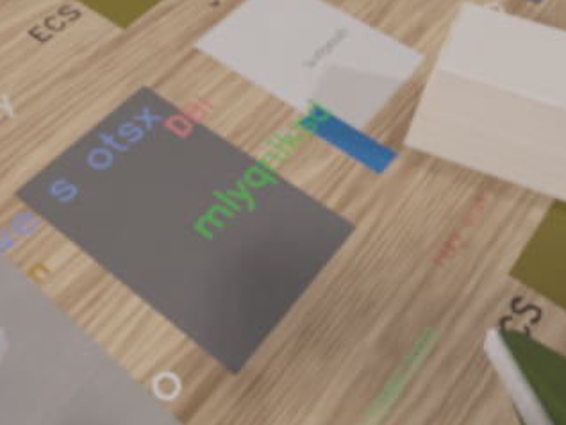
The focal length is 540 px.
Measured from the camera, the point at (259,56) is 22 centimetres away.
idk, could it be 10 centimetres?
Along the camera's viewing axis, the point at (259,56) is 22 centimetres out.
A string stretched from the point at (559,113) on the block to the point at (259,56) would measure 11 centimetres.
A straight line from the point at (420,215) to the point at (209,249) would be 7 centimetres long.
